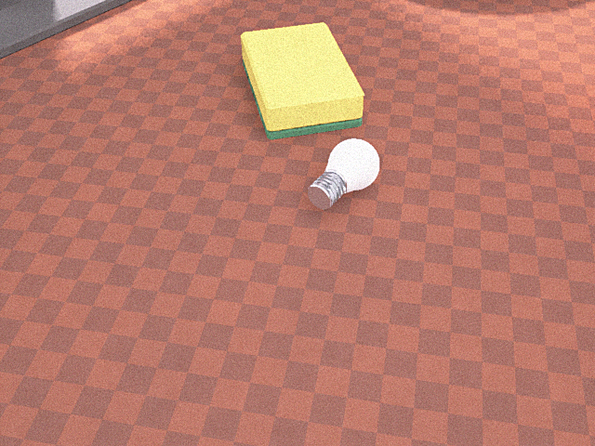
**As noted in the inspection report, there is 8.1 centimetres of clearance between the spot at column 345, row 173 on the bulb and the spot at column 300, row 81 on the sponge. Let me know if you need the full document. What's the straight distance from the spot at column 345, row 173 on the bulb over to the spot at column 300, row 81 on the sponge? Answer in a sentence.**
From the spot at column 345, row 173 on the bulb to the spot at column 300, row 81 on the sponge it is 8.1 centimetres.

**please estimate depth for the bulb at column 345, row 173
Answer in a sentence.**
The depth of the bulb at column 345, row 173 is 33.3 centimetres.

